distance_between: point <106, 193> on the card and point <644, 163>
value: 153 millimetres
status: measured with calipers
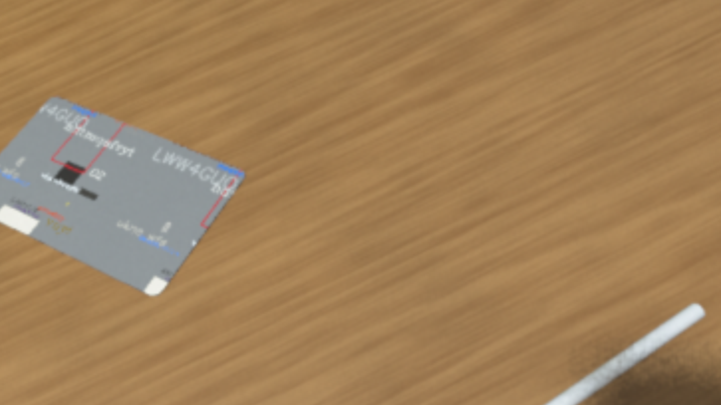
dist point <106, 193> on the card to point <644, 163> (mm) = 153
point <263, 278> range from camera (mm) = 228
